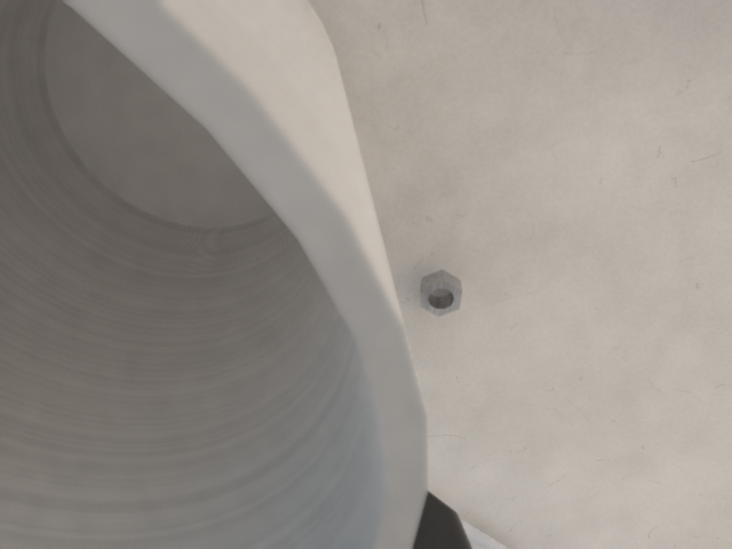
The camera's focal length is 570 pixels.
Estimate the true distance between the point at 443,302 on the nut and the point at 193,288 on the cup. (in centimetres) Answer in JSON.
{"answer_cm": 6.1}
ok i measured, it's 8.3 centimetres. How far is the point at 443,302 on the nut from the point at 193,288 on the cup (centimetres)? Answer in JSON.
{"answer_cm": 8.3}
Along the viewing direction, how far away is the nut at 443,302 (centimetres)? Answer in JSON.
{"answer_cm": 19.6}
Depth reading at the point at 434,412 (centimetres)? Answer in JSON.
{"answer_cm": 23.1}
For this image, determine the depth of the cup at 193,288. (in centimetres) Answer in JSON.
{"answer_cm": 16.1}
